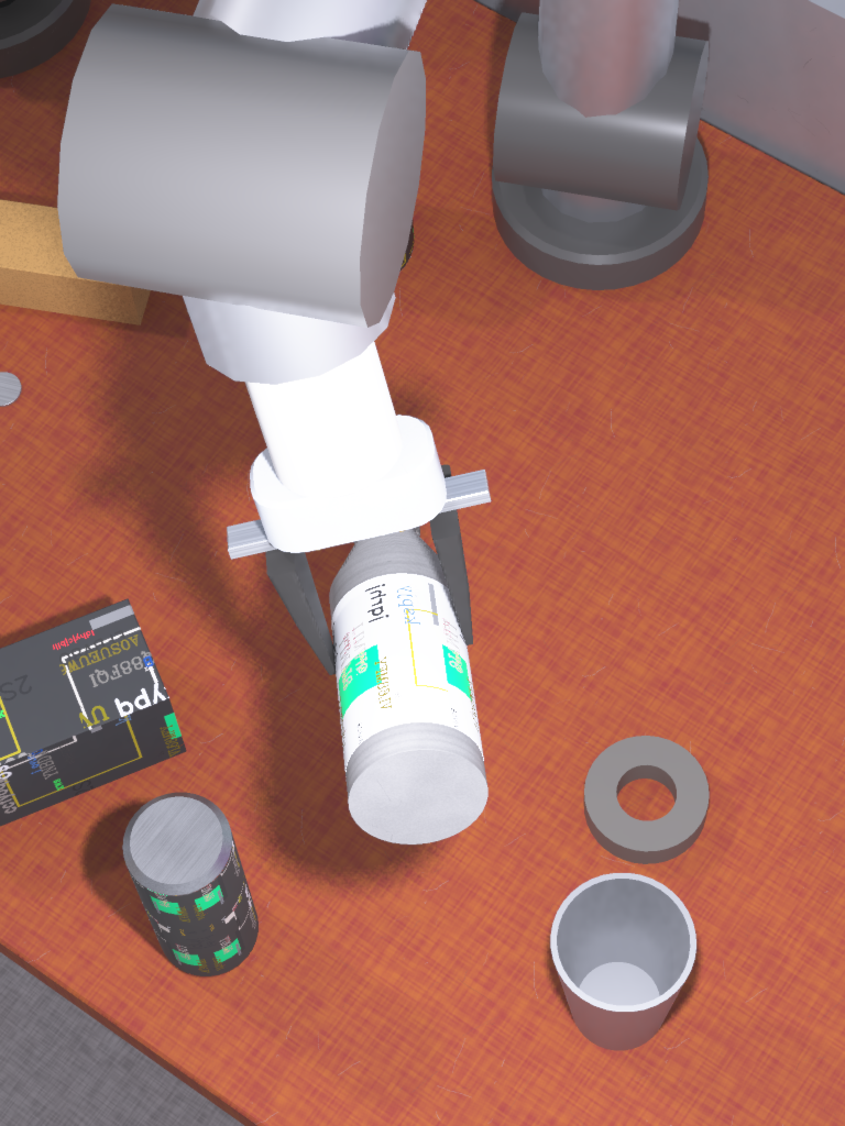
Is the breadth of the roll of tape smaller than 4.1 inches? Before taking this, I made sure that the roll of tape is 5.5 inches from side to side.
nope
